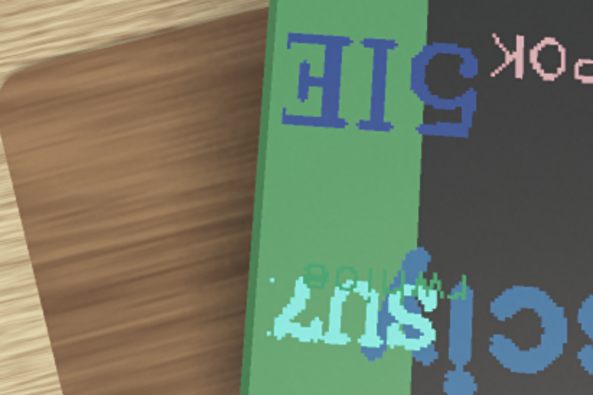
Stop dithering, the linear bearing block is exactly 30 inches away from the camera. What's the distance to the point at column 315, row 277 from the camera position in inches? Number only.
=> 5.1
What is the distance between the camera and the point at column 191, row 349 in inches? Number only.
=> 13.8
